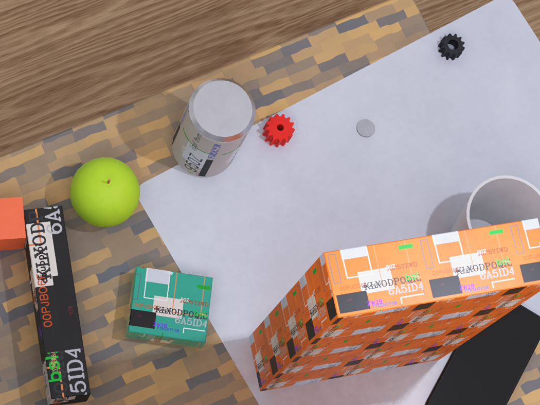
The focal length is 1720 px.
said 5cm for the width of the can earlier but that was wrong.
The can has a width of 6cm.
